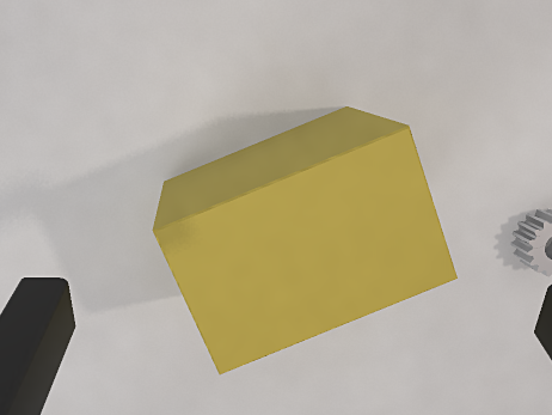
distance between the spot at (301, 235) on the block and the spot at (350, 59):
9.9cm
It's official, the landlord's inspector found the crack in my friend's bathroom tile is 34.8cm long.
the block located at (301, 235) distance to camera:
18.5cm
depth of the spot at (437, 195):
27cm
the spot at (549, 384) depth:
30.4cm
